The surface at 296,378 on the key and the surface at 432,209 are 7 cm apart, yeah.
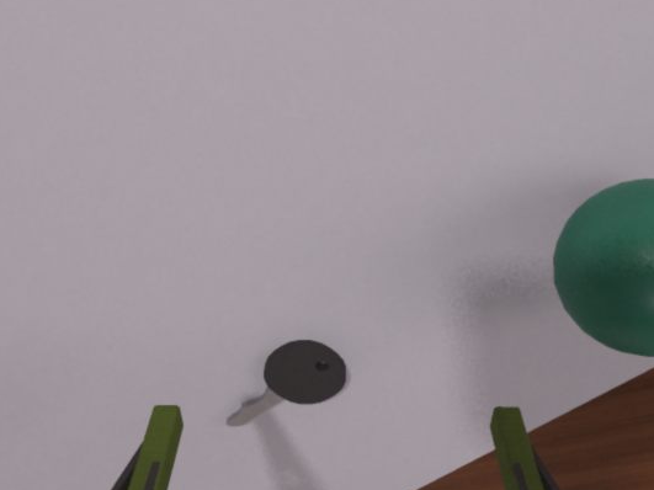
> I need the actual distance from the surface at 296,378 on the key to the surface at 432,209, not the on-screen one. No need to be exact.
A string stretched from the surface at 296,378 on the key to the surface at 432,209 would measure 7 cm.
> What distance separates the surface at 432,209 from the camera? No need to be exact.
The depth of the surface at 432,209 is 16 cm.
